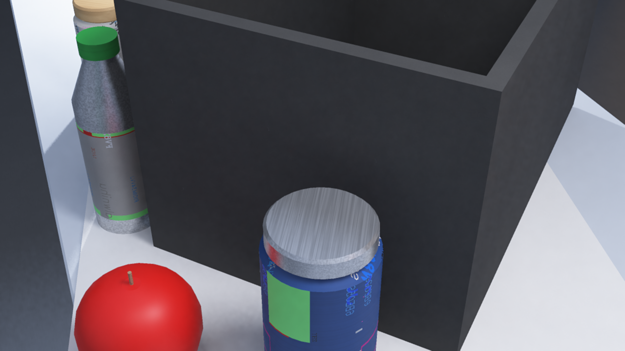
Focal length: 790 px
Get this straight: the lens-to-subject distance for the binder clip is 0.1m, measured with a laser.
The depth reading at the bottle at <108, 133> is 0.6m.
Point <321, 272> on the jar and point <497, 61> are 0.16m apart.
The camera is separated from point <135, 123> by 0.57m.
